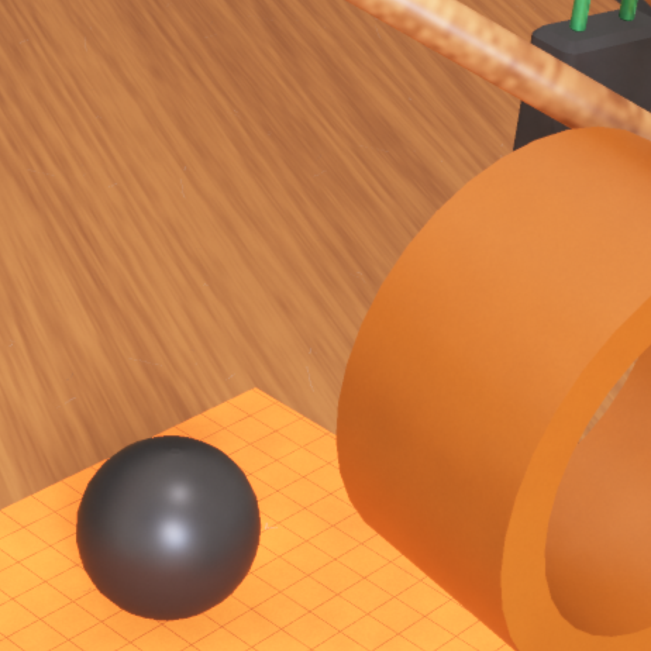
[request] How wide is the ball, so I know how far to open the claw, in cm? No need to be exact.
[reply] For the ball, the width is 5 centimetres.
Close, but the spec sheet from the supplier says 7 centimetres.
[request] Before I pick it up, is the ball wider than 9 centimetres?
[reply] no
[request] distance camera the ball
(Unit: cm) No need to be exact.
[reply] The camera depth at the ball is 76 centimetres.
